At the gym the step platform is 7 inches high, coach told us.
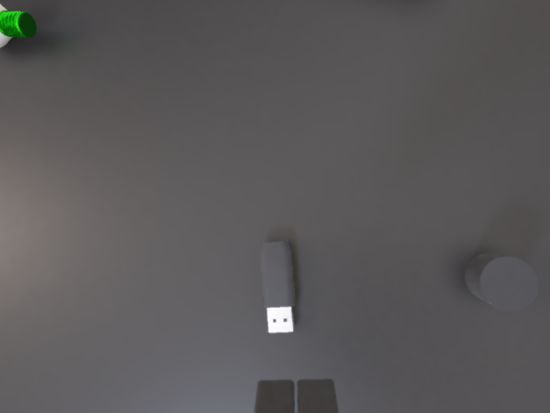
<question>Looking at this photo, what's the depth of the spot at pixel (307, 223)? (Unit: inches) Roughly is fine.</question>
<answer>8</answer>
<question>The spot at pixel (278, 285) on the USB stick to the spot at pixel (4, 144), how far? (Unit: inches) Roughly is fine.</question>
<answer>7</answer>
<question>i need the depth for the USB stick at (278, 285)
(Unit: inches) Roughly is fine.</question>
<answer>8</answer>
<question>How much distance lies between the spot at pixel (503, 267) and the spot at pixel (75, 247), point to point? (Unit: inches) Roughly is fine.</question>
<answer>8</answer>
